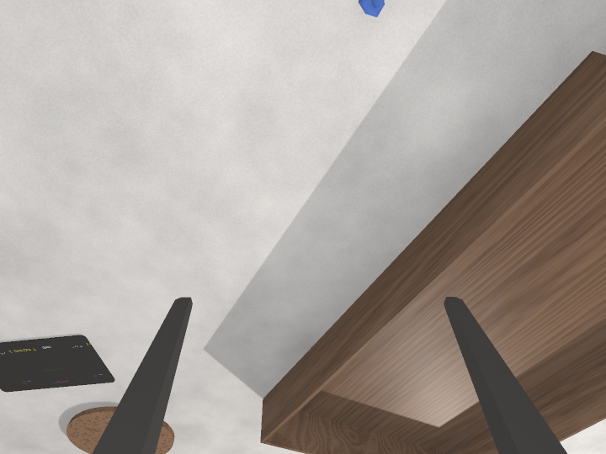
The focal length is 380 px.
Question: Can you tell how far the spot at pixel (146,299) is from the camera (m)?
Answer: 0.233m

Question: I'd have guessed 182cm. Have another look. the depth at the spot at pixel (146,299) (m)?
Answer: 0.233m

